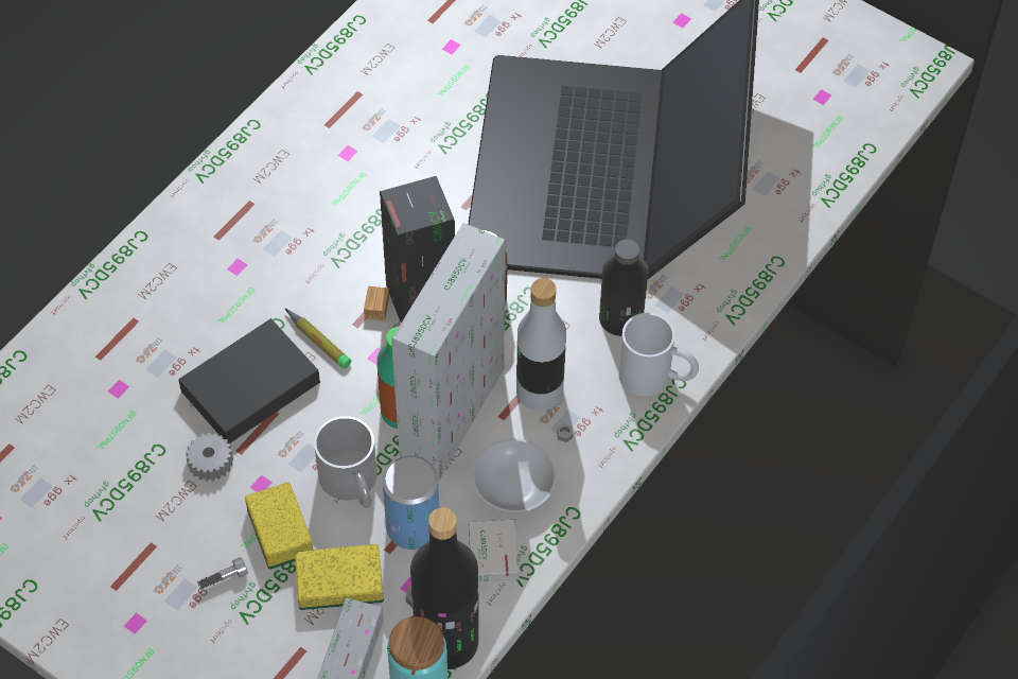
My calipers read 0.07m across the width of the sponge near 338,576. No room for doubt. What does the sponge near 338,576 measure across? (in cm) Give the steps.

Physical size = 7.0 cm, as given
So the width is 7.0 cm.
